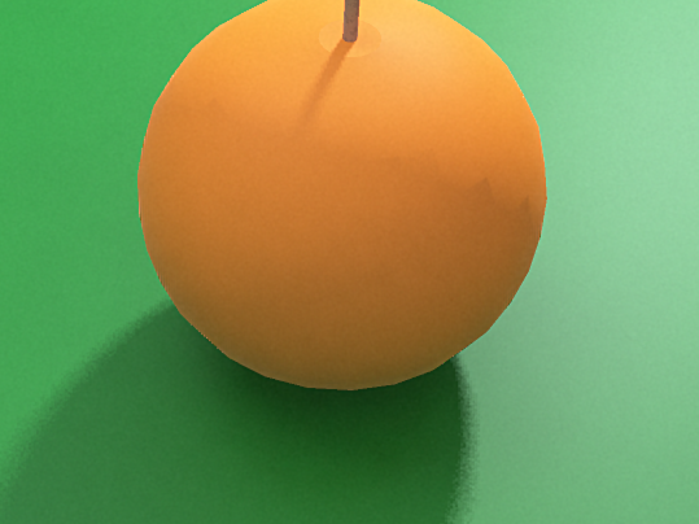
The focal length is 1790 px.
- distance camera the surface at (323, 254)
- The surface at (323, 254) sits 28.8 cm from the camera.
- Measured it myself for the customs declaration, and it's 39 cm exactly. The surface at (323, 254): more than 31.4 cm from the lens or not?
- Yes
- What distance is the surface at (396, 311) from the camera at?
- The z-distance from the camera to the surface at (396, 311) is 39.8 cm.
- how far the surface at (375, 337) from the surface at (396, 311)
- Measured point to point, the surface at (375, 337) and the surface at (396, 311) are 0.9 cm apart.
